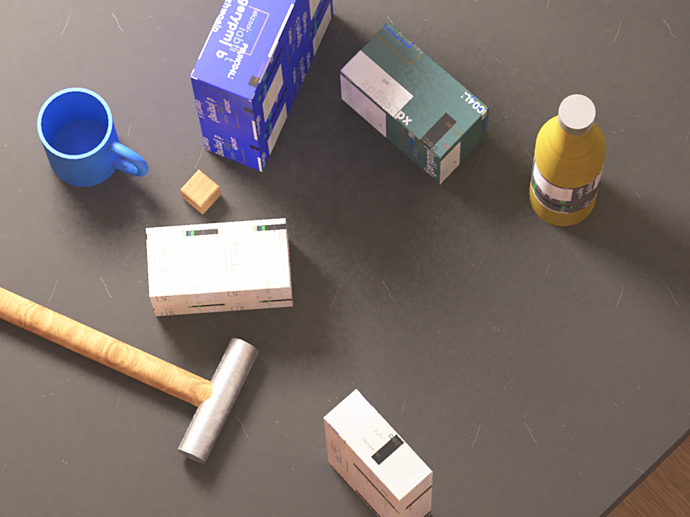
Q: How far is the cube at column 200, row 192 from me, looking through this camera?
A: 265cm
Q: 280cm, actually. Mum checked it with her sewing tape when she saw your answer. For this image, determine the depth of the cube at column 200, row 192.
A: 280cm
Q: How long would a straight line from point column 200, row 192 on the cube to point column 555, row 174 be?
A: 35cm
